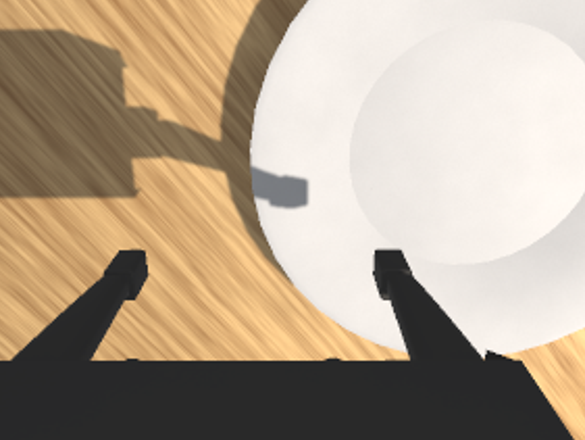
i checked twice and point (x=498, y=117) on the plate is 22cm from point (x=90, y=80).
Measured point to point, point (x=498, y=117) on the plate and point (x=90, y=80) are 22cm apart.
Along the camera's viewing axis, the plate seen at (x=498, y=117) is 27cm out.
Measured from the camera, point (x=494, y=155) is 28cm away.
